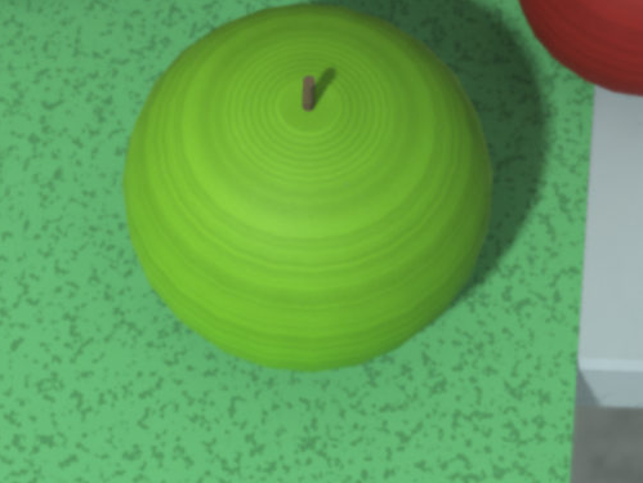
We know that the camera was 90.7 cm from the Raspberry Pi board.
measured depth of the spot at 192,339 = 41.1 cm
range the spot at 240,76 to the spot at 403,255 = 4.9 cm
